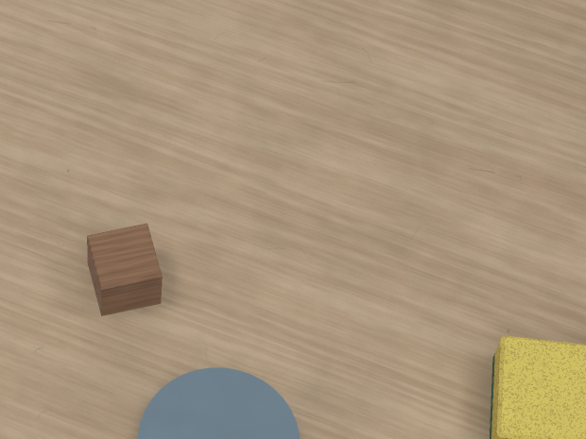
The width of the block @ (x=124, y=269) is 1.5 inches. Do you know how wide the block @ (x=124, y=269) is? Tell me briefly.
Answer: According to the information above, 1.5 inches.
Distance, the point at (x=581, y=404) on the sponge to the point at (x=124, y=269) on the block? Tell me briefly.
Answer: It comes to 10.4 inches.
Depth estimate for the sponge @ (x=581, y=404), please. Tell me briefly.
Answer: The depth is 42.8 inches.
